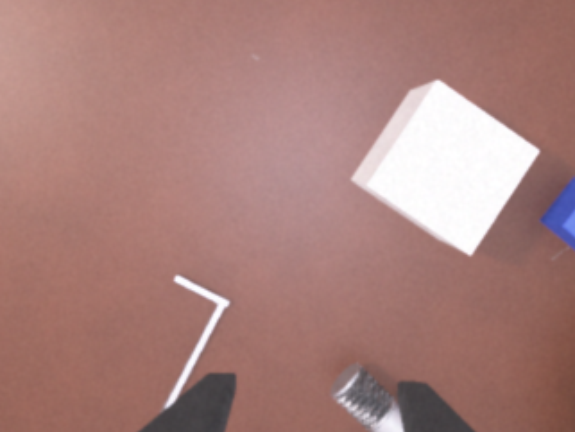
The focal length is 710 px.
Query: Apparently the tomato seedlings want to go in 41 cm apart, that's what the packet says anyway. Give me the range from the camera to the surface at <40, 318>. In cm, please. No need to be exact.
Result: Around 34 cm
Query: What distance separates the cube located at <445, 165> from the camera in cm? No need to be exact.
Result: Around 29 cm
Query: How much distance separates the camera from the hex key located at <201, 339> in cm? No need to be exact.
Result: Around 34 cm
